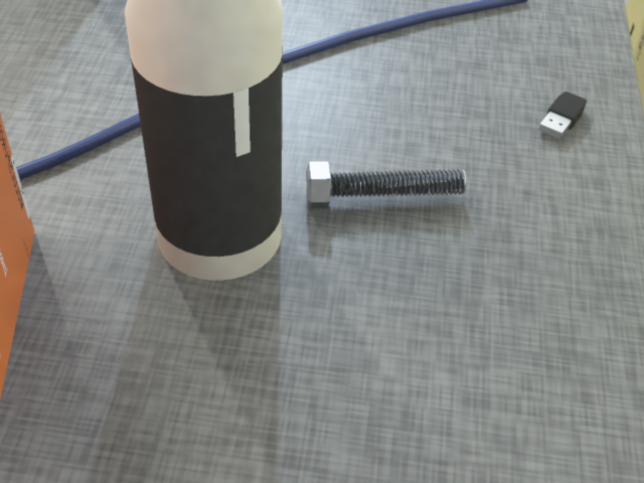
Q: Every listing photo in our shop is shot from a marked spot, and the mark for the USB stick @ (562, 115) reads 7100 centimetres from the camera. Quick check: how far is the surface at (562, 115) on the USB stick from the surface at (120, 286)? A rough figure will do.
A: around 23 centimetres
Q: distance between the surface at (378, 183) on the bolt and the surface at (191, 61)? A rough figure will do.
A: around 13 centimetres
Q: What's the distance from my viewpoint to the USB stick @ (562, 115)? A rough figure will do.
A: That 7100 centimetres doesn't fit this picture. I'd estimate 44 centimetres.
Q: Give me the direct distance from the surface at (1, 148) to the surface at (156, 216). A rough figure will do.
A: around 7 centimetres
